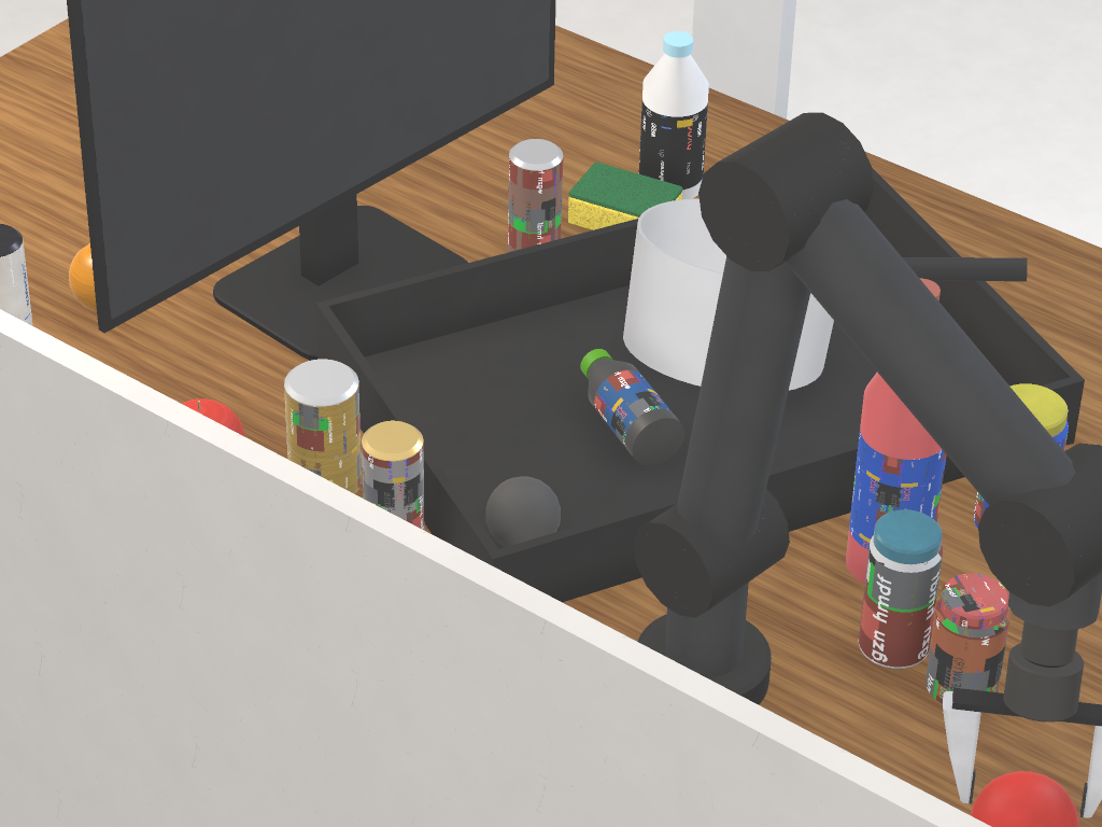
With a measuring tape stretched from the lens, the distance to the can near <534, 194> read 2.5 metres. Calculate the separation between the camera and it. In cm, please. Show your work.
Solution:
Depth ≈ 250.0 cm, as given
So the depth is 250.0 cm.
